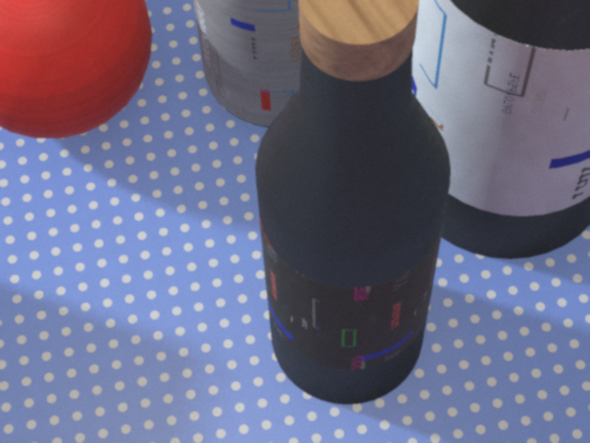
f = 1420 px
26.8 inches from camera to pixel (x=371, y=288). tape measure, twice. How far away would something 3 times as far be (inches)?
80.4 inches
